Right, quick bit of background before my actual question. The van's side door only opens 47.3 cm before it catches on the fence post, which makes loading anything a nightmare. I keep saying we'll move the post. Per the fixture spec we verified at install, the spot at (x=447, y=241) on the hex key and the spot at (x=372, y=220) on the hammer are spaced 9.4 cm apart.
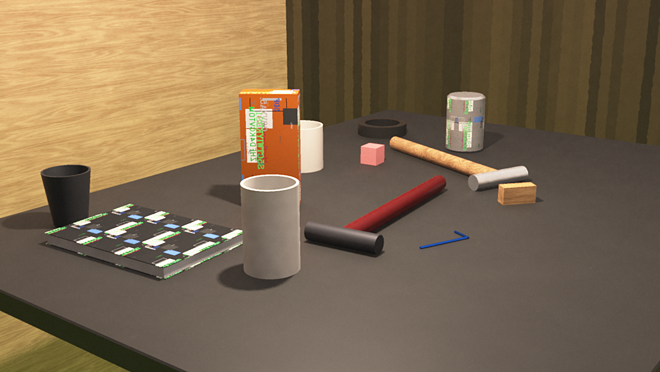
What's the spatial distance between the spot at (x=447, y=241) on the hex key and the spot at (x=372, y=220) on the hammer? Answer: 9.4 cm.
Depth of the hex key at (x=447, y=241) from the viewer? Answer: 95.2 cm.
